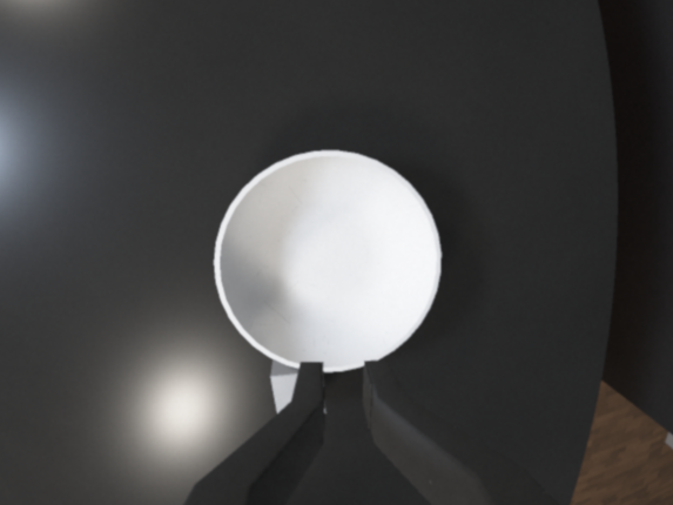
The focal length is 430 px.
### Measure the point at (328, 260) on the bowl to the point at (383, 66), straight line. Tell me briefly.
134 millimeters

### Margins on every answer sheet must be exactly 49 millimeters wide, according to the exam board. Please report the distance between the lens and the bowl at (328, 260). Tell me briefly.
Looks like 280 millimeters.

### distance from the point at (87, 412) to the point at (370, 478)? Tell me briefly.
They're about 242 millimeters apart.

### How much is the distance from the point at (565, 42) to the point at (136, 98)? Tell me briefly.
316 millimeters or so.

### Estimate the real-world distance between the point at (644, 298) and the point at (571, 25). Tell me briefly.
Estimated: 500 millimeters.

